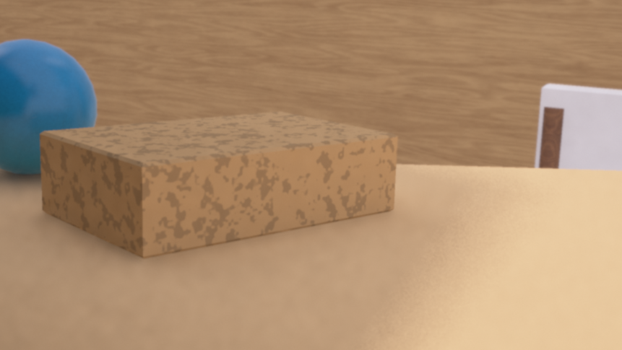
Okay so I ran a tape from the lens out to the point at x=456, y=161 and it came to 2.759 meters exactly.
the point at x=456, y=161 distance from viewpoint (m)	2.759
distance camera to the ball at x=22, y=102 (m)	0.301
